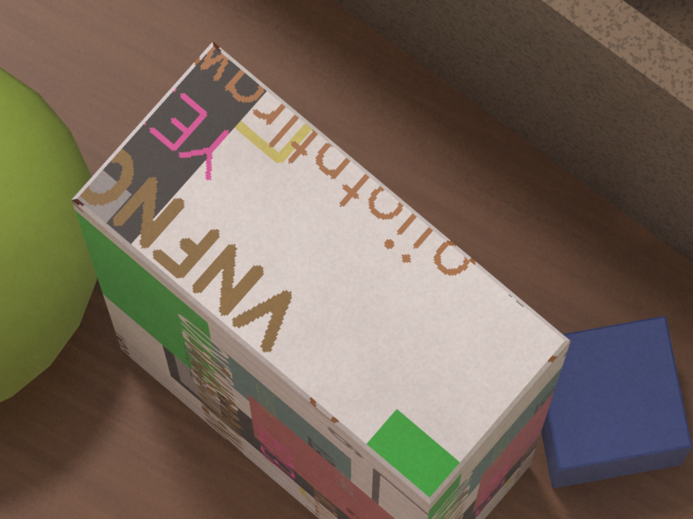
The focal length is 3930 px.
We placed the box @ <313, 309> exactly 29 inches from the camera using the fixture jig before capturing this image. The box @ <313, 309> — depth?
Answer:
29 inches
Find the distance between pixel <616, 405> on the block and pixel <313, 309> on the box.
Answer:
6.1 inches
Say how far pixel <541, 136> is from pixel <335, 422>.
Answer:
7.3 inches
